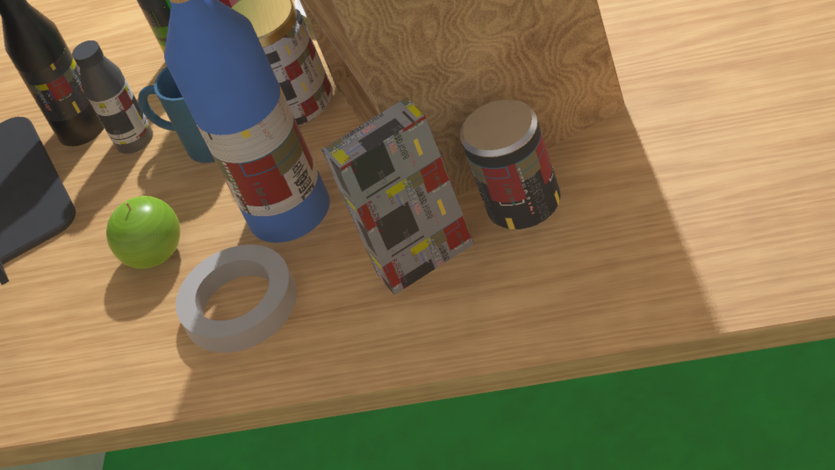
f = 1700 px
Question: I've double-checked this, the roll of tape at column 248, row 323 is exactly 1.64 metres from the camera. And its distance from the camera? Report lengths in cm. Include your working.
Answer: Depth ≈ 164.0 cm, as given
There's nothing to calculate: the depth is 164.0 cm.
